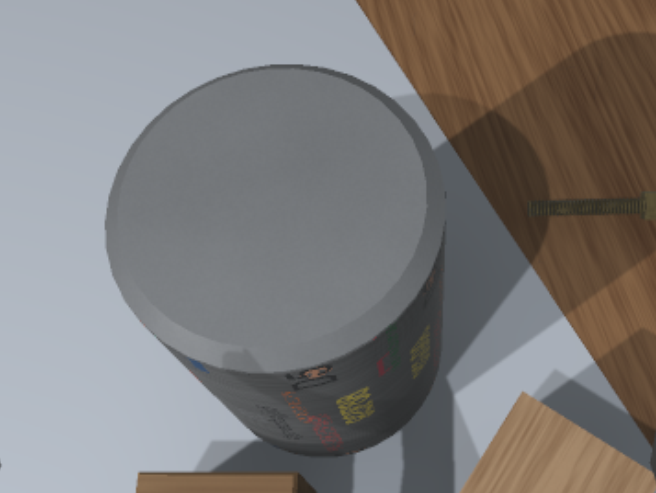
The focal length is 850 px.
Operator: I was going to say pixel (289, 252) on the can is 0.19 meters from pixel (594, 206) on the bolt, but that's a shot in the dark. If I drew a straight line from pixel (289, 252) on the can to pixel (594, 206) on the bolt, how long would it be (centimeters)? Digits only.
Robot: 14.7
